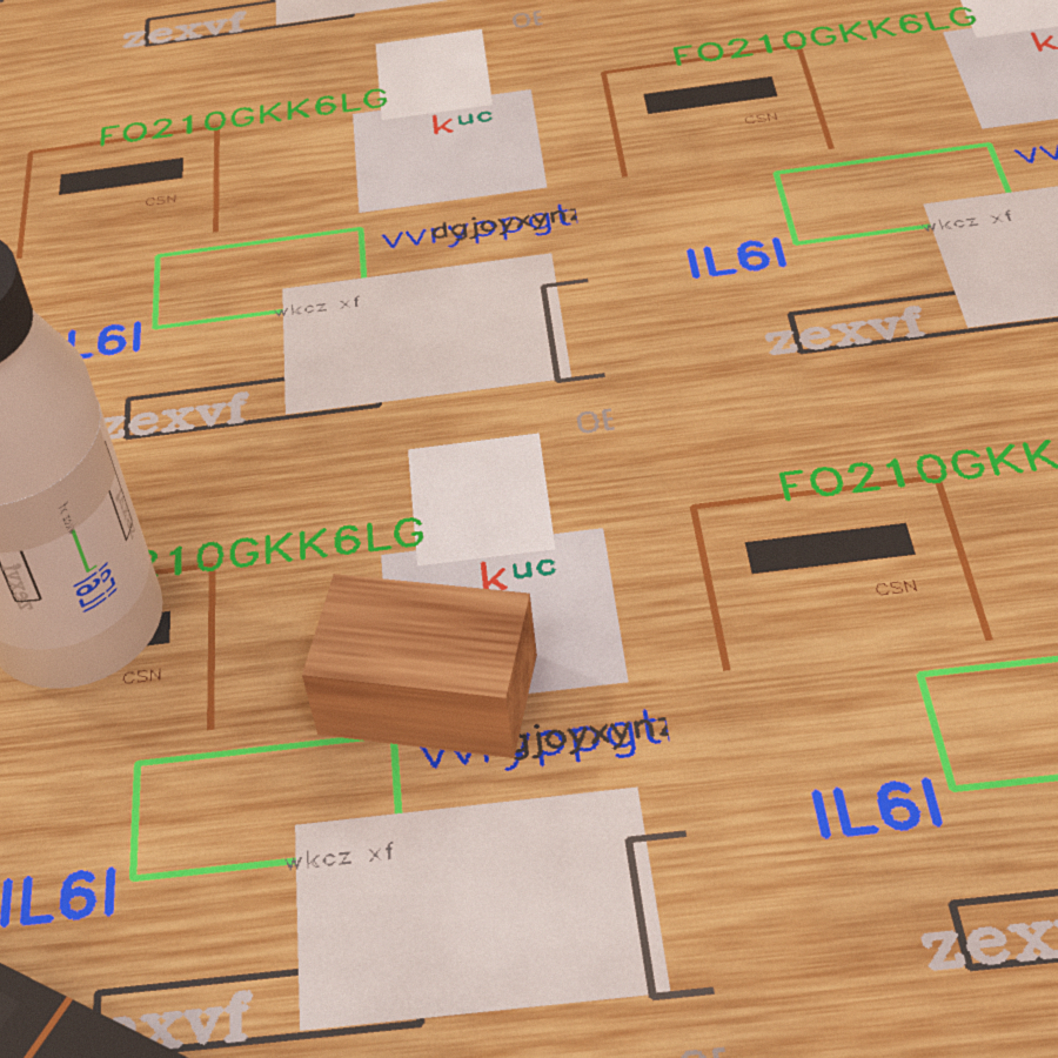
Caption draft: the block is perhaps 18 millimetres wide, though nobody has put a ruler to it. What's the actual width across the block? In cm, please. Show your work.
Distance from the camera ~ 42.9 cm
Edge pixels: (310, 650), (531, 676)
Size in the image = sqrt((531 - 310)**2 + (676 - 650)**2) = 223 px
Focal length ~ 1980 px
Physical size = distance from the camera * size in the image / focal length = 42.9 * 223 / 1980 = 4.8 cm
